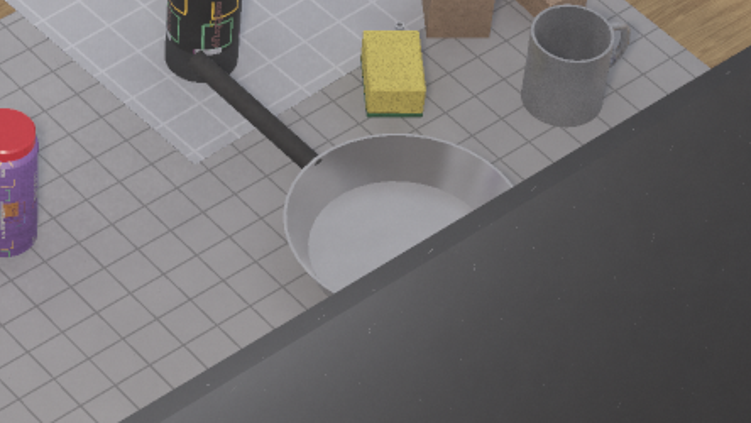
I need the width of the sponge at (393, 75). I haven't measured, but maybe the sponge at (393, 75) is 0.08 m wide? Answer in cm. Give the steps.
Distance from the camera ≈ 333.2 cm
Edges: (362, 74), (423, 74)
Size in the image = 423 - 362 = 61 px
Focal length ≈ 3280 px
Physical size = distance from the camera × size in the image / focal length = 333.2 × 61 / 3280 = 6.2 cm
